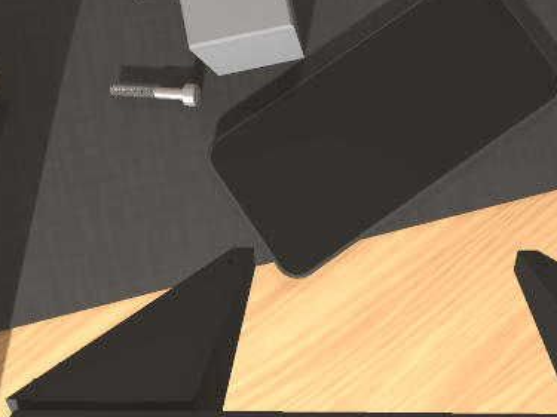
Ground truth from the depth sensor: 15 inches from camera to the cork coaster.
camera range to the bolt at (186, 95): 7.6 inches
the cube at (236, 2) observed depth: 6.2 inches
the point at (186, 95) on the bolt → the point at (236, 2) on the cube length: 2 inches
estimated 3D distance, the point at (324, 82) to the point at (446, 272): 3.9 inches
